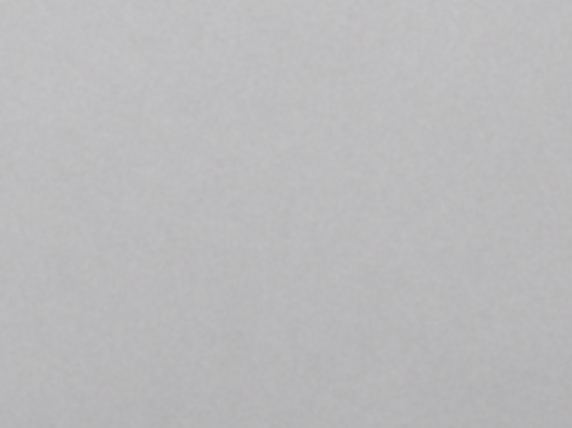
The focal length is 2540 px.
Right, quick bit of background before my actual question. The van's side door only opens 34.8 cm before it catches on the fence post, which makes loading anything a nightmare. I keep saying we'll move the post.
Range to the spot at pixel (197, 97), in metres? approx. 0.398 meters
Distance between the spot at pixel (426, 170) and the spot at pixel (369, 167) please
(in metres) approx. 0.009 meters
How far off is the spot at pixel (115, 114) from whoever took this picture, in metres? approx. 0.399 meters
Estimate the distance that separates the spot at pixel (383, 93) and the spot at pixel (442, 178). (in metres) approx. 0.017 meters
